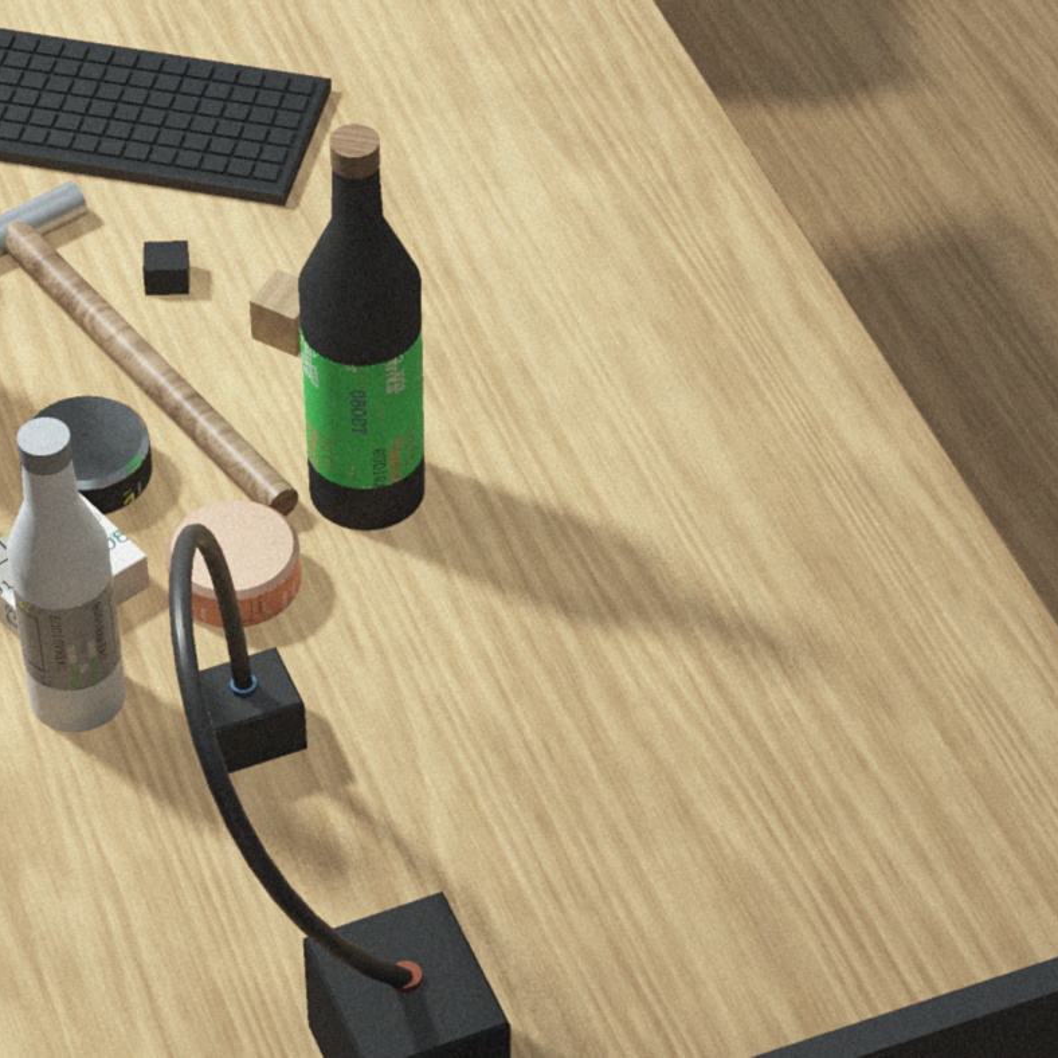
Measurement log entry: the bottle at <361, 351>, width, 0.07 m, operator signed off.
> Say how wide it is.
0.07 m.
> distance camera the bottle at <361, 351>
2.06 m.
